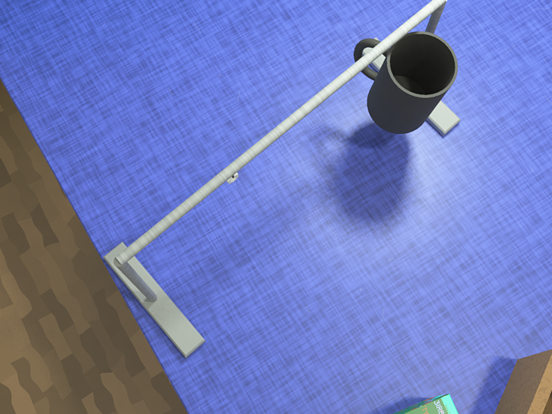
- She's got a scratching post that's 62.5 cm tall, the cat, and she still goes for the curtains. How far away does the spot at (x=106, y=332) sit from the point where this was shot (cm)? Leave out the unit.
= 174.3
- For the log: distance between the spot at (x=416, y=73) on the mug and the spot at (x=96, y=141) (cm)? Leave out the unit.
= 41.3
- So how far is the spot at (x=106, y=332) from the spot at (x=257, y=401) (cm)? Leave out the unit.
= 96.8
